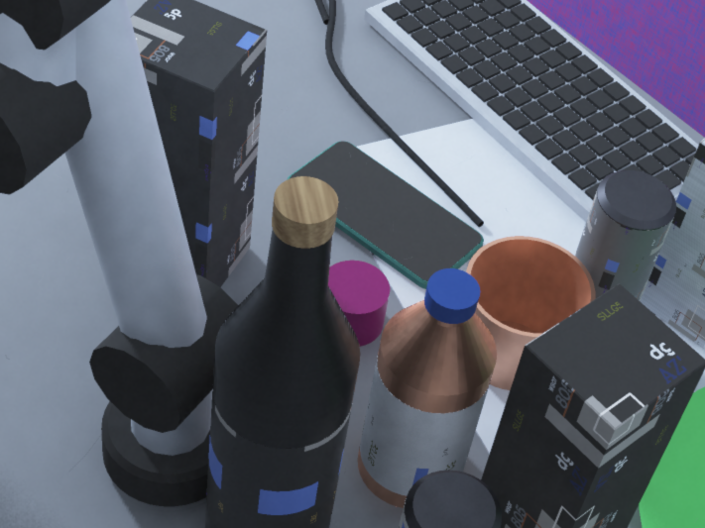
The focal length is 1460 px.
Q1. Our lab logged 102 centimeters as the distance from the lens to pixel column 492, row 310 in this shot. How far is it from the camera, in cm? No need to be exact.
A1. 102 centimeters

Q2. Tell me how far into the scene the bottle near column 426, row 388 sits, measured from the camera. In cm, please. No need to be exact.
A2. 83 centimeters

